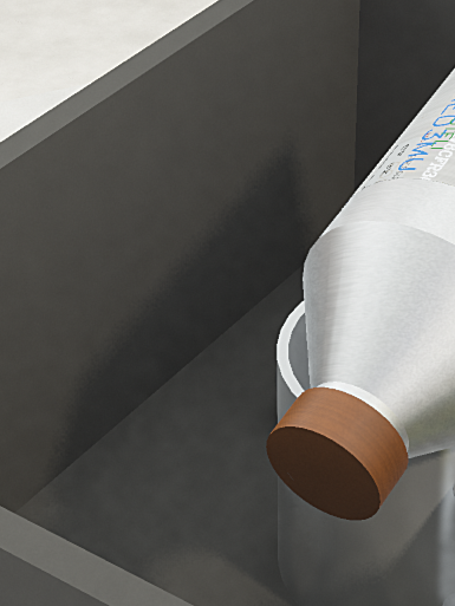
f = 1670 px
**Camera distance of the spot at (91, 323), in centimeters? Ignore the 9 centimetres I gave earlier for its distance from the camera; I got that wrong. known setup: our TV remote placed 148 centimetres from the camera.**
51

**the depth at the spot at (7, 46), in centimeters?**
242

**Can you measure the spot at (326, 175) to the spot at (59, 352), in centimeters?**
15

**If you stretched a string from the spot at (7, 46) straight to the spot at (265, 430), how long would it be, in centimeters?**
195

